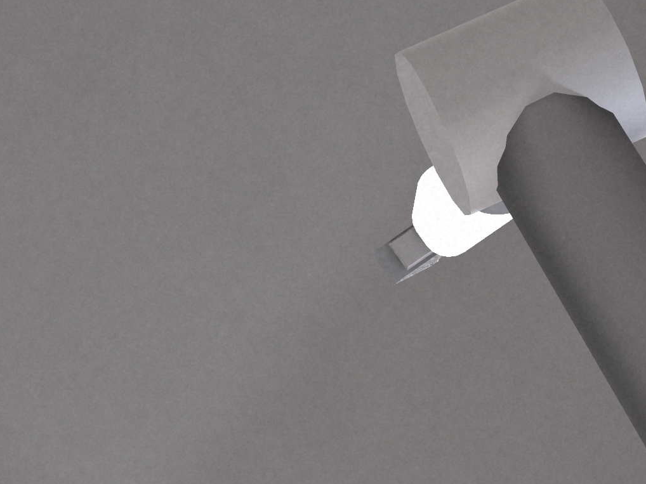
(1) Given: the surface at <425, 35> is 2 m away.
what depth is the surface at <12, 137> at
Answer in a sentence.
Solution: The depth is 1.982 m.
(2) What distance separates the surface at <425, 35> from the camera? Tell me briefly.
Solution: Depth: 2 m.
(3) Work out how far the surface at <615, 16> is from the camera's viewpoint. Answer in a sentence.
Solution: The depth is 2.003 m.
